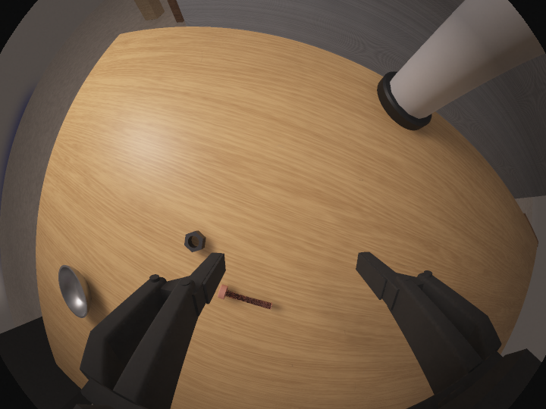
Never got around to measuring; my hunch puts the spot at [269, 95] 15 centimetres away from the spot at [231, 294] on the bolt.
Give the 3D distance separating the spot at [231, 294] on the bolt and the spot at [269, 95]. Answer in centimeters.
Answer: ~22 centimetres
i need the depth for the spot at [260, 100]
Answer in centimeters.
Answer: ~20 centimetres
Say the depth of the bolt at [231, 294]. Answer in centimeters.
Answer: ~17.7 centimetres
